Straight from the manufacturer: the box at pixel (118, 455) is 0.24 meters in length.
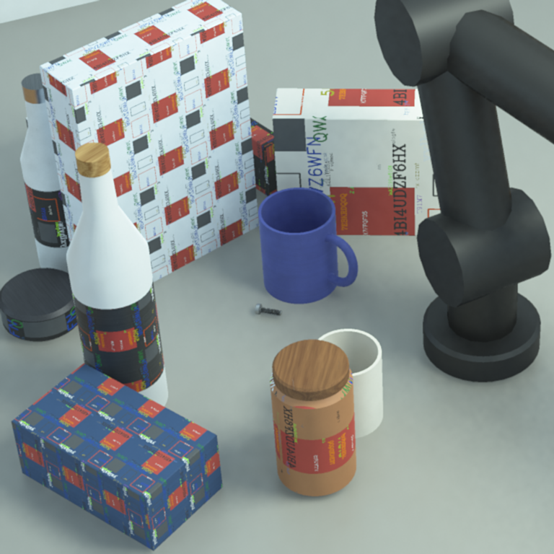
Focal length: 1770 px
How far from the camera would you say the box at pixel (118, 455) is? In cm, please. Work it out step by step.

True size = 24.0 cm (as stated)
Endpoints: (34, 403), (204, 504)
Size in pixels = √((204 - 34)² + (504 - 403)²) = 198 px
Depth = focal length · true size / size in pixels = 1770 · 24.0 / 198 = 214.5 cm
